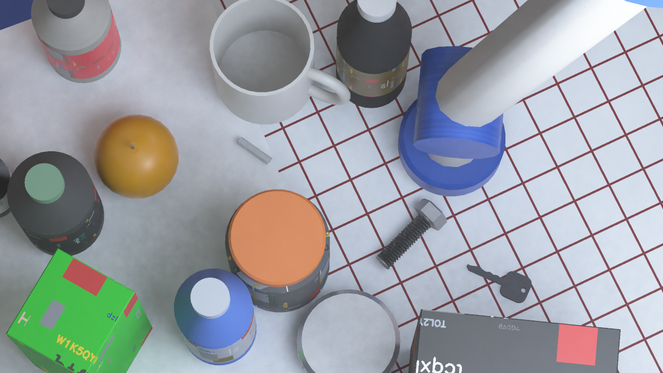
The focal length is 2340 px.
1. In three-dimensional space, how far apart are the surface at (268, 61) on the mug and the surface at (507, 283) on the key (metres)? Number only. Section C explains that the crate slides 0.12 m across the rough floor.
0.28
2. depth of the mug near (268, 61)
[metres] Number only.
2
